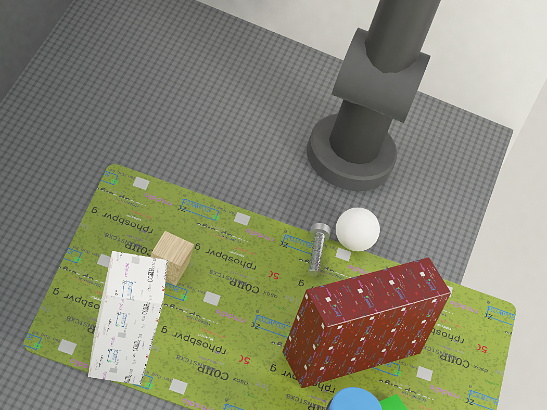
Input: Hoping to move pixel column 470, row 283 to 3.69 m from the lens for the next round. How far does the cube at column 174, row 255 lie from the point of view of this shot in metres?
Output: 2.17
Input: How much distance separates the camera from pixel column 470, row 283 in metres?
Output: 3.17
